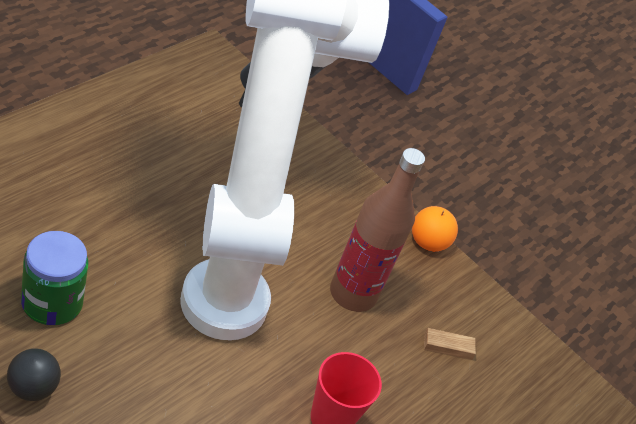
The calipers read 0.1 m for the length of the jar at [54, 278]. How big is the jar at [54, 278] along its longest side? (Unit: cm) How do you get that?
Physical span = 10.0 cm (from the question)
No estimate is needed, so the answer is 10.0 cm.
